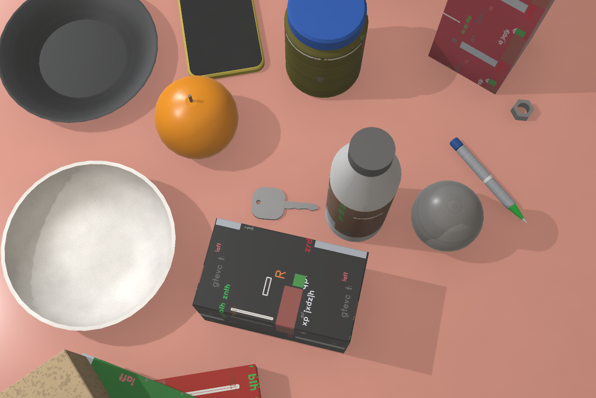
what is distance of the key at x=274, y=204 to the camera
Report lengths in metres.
0.613 m

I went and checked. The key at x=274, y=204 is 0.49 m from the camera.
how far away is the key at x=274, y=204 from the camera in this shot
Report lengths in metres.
0.49 m

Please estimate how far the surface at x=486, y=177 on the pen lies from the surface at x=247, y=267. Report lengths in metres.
0.179 m

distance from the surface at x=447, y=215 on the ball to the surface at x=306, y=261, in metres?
0.093 m

